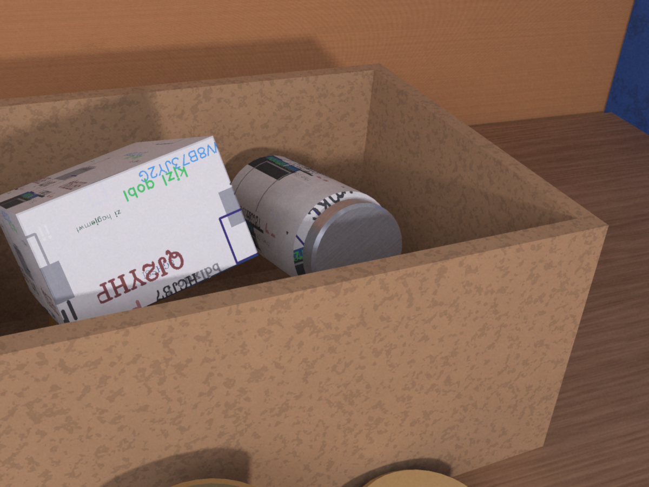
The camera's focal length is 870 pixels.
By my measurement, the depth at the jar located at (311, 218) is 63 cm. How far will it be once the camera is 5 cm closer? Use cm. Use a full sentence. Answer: That would be 58 cm.
